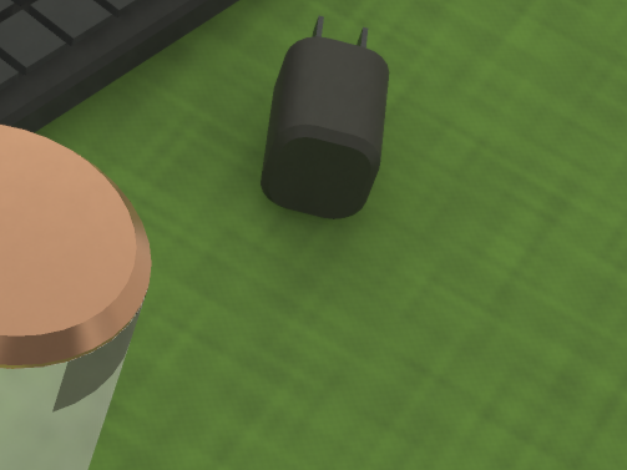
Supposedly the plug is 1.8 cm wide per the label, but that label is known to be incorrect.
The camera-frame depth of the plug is 77 cm.
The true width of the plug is 3.2 cm.
